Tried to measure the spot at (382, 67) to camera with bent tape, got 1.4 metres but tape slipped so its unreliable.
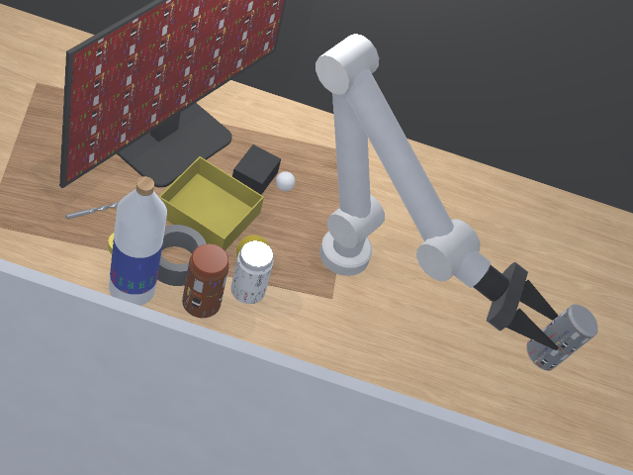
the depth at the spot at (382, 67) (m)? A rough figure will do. That's 3 metres.
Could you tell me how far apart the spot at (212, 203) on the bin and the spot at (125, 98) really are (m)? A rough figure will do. That's roughly 0.3 metres.
